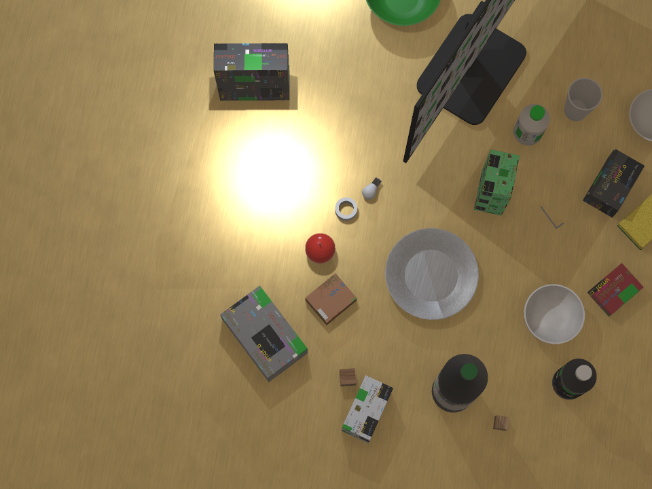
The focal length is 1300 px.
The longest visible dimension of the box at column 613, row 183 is 0.13 m.
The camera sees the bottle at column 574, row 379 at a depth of 2.56 m.
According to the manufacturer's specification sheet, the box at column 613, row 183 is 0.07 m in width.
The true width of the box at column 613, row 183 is 0.07 m.
